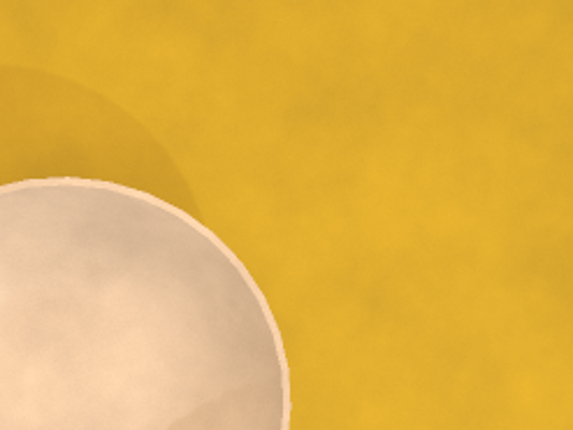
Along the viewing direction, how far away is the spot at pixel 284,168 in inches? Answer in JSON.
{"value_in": 17.7}
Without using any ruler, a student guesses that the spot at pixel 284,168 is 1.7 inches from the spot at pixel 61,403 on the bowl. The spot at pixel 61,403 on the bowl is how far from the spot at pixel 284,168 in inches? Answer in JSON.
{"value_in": 5.8}
